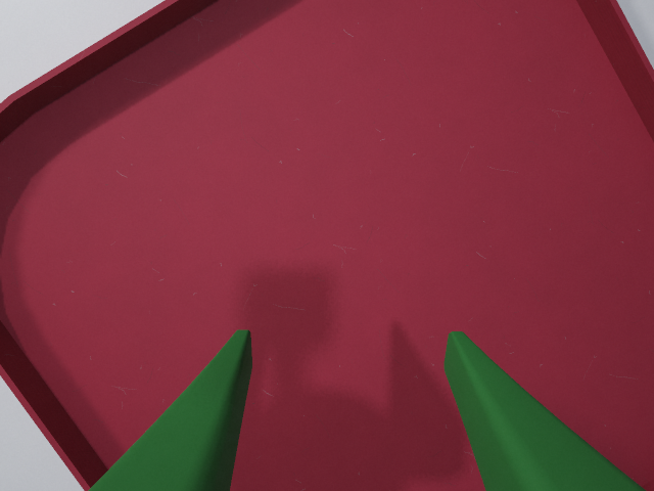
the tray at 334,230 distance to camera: 22.4 centimetres
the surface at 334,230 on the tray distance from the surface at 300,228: 1.6 centimetres
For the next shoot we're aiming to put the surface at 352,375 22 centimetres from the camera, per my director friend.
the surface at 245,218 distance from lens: 22.1 centimetres
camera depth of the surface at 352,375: 22.9 centimetres
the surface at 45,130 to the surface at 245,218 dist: 9.5 centimetres
